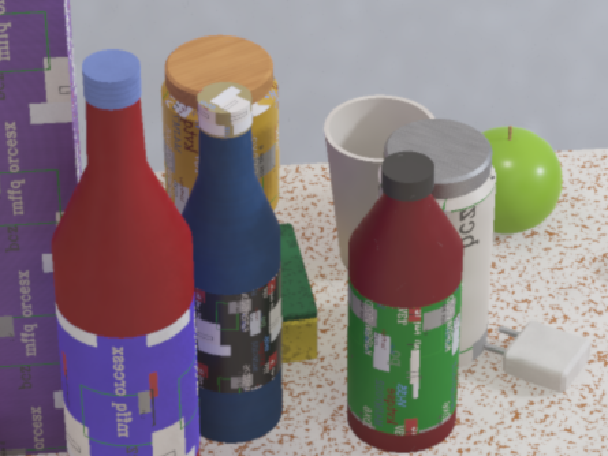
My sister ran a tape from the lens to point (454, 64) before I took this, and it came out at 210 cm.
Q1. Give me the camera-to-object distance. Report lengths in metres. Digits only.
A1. 2.1

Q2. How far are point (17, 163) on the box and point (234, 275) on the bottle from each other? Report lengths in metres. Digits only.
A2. 0.14

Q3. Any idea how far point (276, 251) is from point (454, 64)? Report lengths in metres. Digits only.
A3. 0.64

